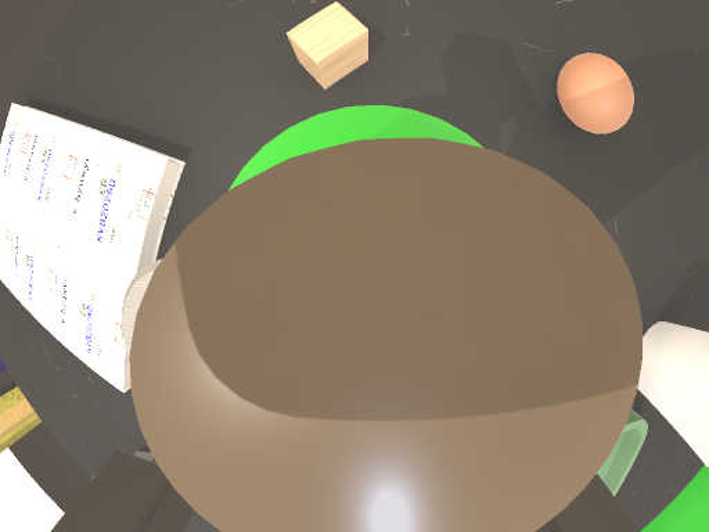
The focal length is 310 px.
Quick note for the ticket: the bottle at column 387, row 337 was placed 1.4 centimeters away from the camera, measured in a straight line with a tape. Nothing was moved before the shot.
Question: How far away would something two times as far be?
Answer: 2.8 centimeters

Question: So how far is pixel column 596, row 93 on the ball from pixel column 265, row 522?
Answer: 20.4 centimeters

